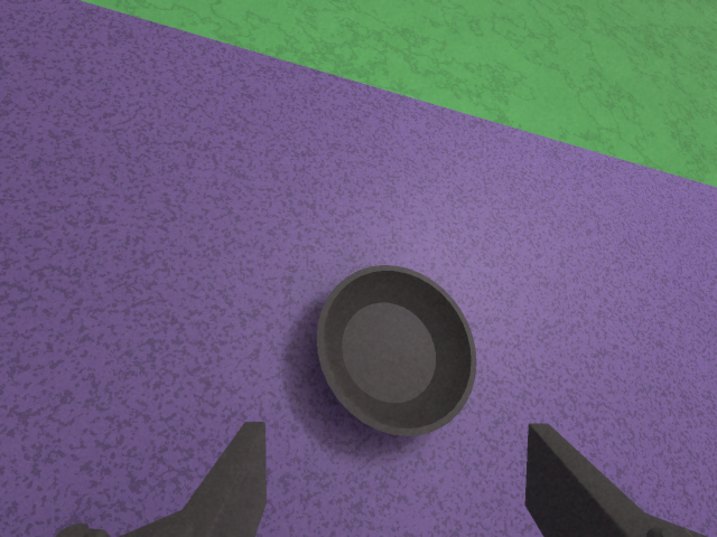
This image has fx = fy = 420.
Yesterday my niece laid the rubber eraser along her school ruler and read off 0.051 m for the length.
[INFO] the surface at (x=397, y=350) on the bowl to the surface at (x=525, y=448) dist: 0.08 m
